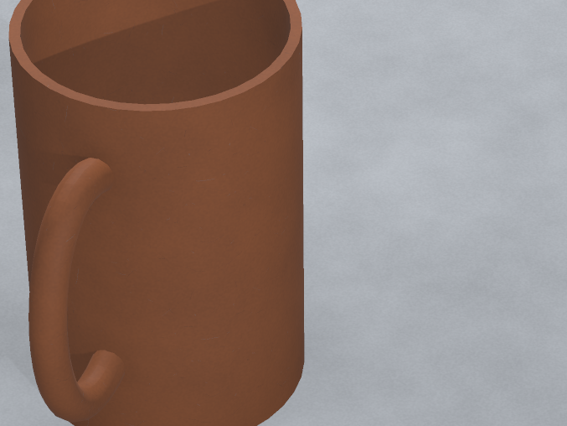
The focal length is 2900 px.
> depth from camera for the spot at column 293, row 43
Somewhere near 75.4 centimetres.
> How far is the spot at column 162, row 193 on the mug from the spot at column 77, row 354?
approx 6.6 centimetres
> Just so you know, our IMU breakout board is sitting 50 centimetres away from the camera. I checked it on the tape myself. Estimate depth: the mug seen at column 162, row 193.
It's 74.7 centimetres away.
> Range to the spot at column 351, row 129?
Close to 91.9 centimetres.
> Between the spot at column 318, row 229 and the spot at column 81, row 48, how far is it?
Approximately 11.5 centimetres.
